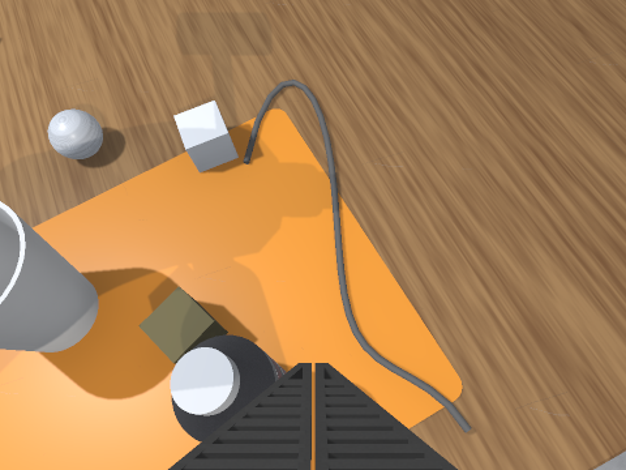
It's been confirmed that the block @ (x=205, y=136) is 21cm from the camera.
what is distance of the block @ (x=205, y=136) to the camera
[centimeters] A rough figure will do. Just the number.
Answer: 21
